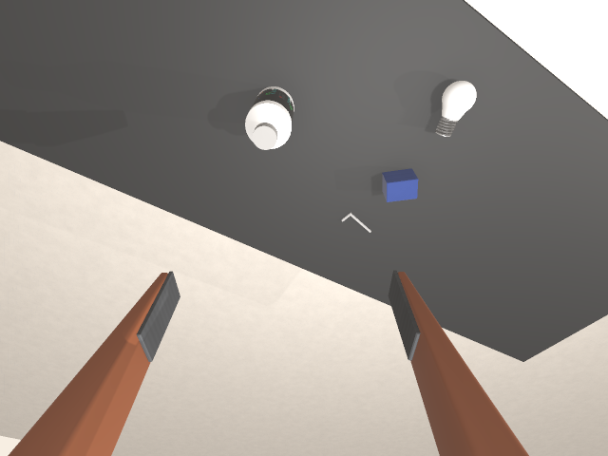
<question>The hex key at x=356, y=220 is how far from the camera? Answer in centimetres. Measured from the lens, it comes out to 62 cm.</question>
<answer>62</answer>
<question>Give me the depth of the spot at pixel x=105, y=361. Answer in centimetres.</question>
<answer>9.4</answer>
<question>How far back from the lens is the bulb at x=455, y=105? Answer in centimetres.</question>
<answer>45.4</answer>
